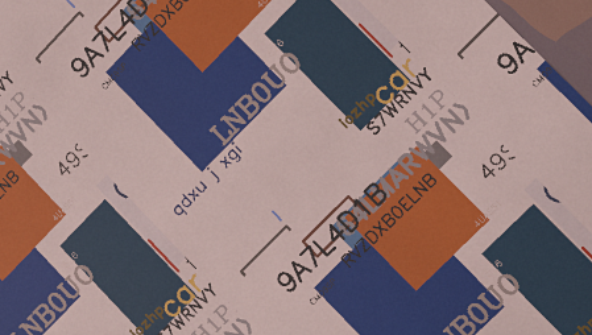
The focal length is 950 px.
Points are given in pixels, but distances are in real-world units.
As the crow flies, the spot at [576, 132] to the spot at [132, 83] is 10.3 cm.
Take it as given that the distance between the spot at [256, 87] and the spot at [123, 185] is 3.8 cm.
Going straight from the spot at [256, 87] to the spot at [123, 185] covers 3.8 cm.
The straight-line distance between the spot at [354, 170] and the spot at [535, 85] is 4.3 cm.
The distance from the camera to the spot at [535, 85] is 20.1 cm.
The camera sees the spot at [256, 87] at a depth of 21.2 cm.
